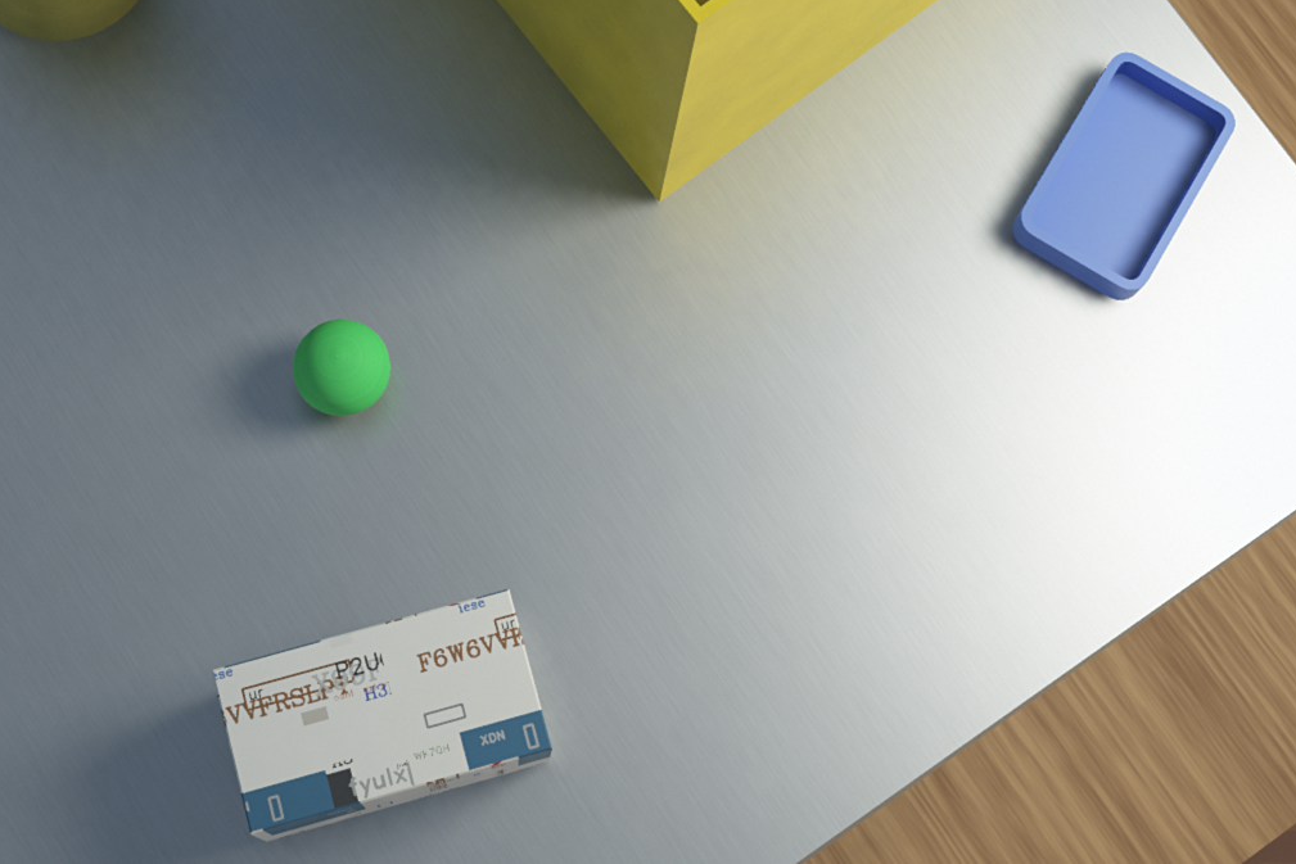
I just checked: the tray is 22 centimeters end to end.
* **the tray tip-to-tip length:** 22 centimeters
